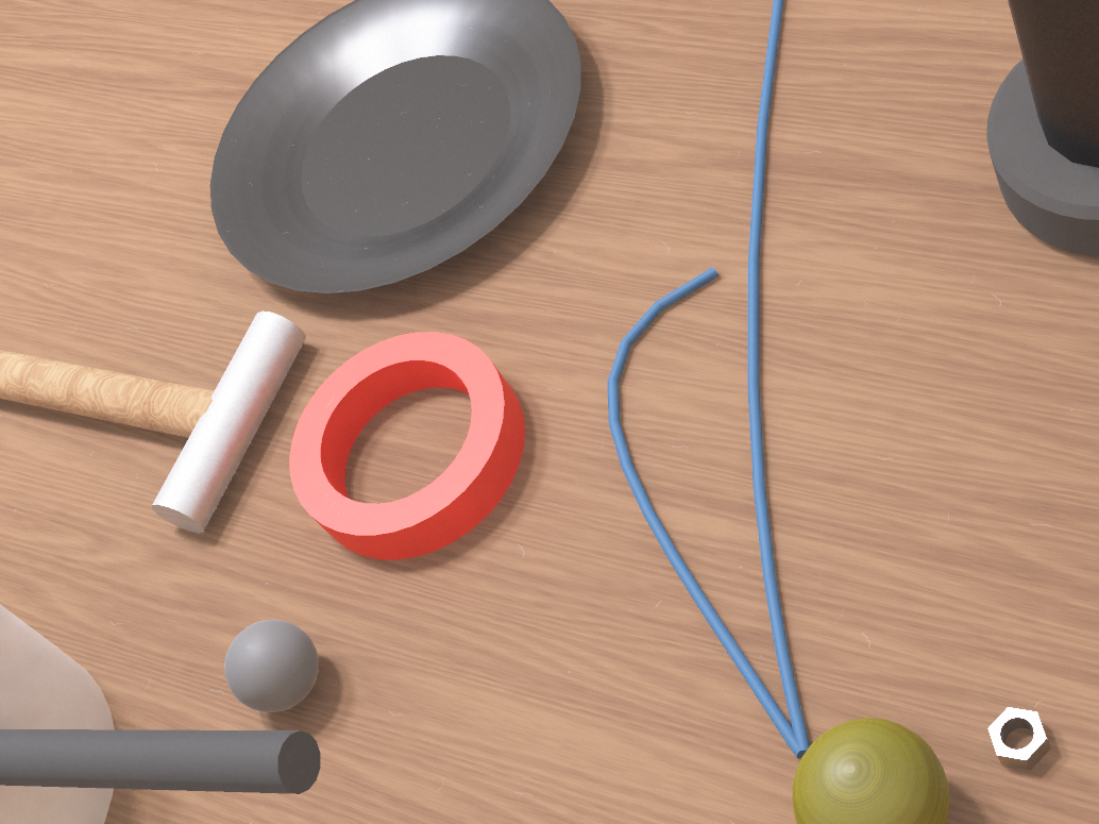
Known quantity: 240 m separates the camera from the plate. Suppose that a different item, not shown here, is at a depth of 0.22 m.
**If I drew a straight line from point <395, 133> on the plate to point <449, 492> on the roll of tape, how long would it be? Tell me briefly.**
Around 0.25 m.

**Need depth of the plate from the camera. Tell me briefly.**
Roughly 0.97 m. The 240 m figure must have the wrong number or unit.

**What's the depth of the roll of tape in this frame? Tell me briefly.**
Approximately 0.81 m.

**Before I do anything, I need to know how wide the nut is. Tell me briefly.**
roughly 0.02 m

